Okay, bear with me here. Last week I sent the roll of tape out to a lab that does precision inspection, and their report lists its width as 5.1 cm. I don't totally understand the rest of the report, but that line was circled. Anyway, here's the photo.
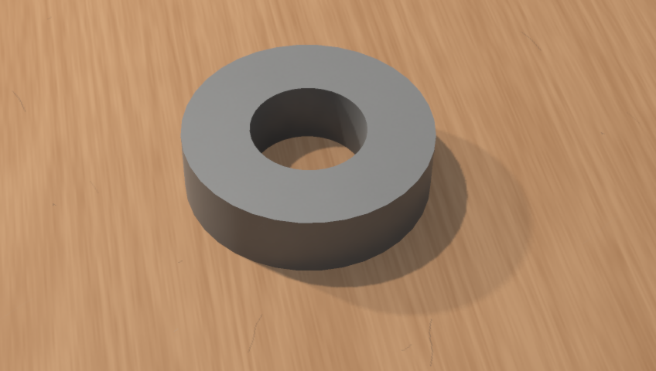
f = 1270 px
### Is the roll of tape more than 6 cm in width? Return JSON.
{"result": false}

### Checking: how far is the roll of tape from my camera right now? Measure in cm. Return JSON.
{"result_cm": 25.1}

